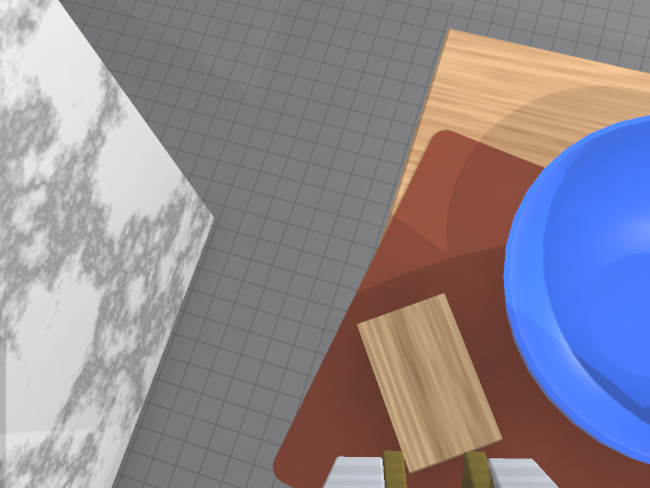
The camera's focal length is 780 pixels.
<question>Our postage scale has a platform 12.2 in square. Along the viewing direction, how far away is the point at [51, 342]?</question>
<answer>Around 32.9 in</answer>
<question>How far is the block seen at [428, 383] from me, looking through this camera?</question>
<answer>Around 16.2 in</answer>
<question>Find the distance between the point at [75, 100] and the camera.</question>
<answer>Around 29.7 in</answer>
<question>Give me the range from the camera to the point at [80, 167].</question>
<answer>Around 31.3 in</answer>
